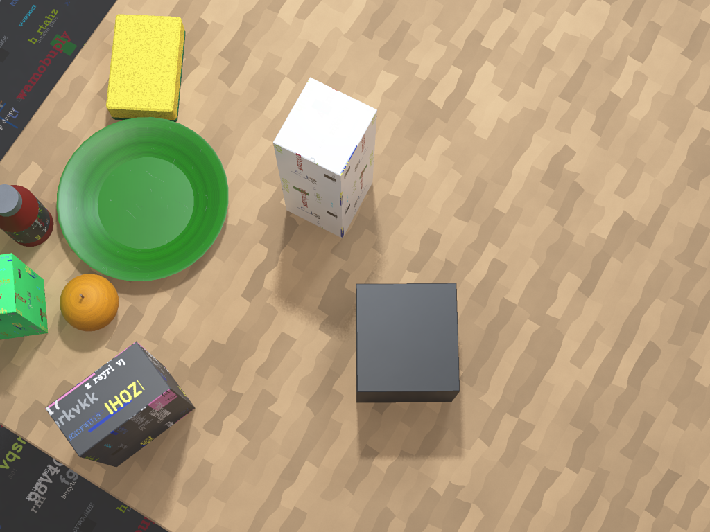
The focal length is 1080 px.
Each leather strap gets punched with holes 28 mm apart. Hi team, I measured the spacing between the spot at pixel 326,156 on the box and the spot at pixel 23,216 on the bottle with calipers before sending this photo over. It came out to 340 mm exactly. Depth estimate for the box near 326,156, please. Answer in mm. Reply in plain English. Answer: The camera is 975 mm from the box near 326,156.
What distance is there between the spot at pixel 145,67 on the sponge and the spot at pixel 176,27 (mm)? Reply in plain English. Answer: It comes to 57 mm.
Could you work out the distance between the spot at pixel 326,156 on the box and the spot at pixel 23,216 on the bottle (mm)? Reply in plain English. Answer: It comes to 340 mm.
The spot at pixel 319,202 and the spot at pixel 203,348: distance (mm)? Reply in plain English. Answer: 205 mm
